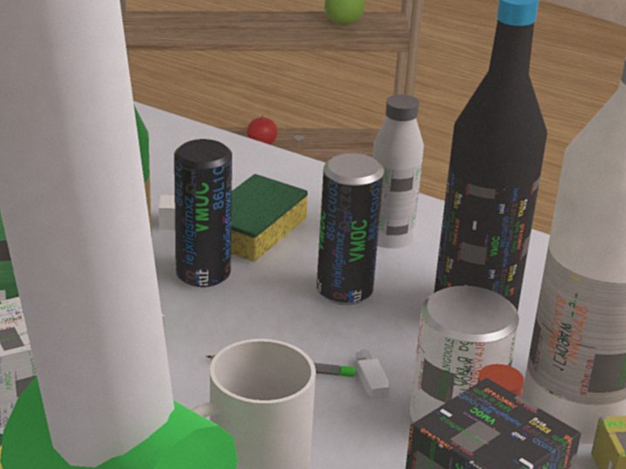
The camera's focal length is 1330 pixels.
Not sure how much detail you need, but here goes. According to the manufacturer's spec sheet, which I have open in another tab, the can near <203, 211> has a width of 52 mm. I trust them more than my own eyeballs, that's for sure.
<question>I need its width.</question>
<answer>52 mm</answer>
